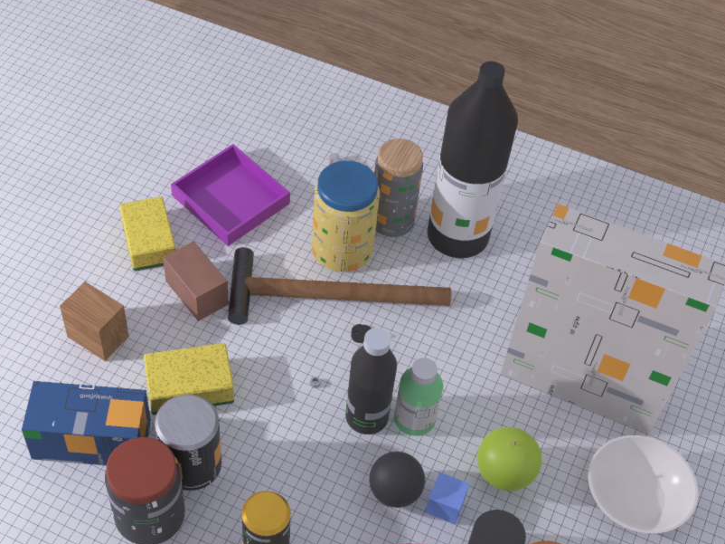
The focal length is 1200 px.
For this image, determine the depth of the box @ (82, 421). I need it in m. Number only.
1.42
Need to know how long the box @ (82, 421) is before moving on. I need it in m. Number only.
0.15
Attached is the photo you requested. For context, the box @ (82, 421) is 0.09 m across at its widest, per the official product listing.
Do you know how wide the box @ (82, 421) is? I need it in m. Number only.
0.09
